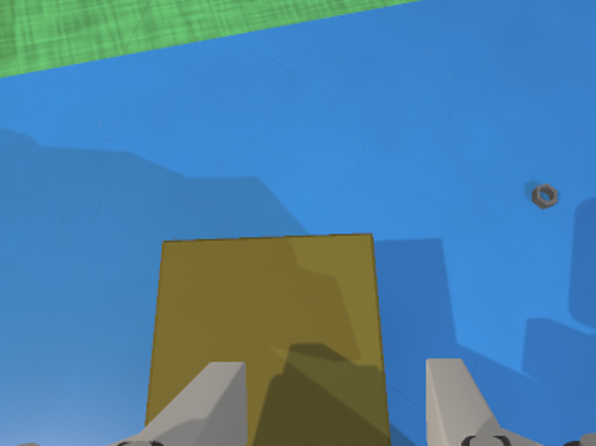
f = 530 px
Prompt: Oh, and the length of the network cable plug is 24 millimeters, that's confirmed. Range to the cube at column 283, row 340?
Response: 143 millimeters.

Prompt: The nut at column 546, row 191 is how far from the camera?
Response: 220 millimeters.

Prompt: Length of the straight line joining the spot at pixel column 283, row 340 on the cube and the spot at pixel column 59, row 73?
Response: 172 millimeters.

